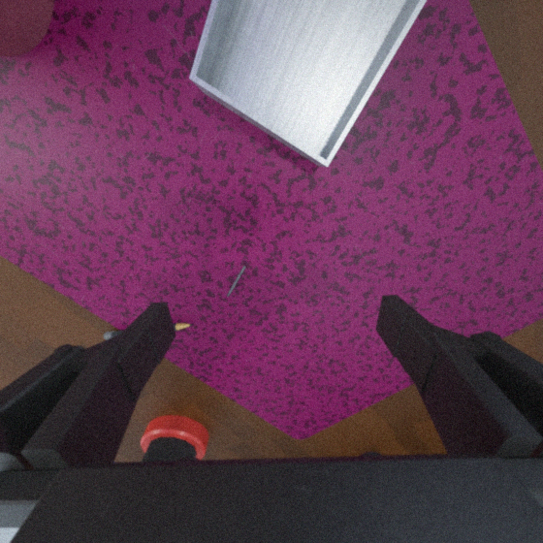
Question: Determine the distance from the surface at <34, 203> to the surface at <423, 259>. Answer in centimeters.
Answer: Estimated: 33.6 cm.

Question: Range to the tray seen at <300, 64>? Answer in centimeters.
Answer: Maybe 13.9 cm.

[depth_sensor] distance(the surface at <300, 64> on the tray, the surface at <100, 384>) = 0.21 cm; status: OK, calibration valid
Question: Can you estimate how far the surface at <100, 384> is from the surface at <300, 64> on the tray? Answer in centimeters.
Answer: 0.21 cm can't be right. It looks like about 19.2 cm.

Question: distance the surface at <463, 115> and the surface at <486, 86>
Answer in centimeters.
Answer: I get 1.8 cm.

